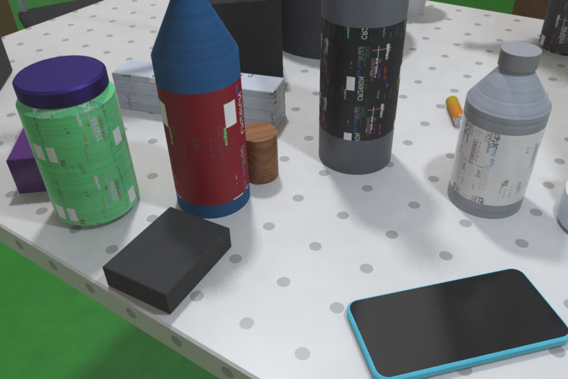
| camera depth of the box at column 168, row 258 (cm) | 41 |
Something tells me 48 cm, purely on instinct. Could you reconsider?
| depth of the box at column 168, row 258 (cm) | 41 |
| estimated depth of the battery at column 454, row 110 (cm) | 61 |
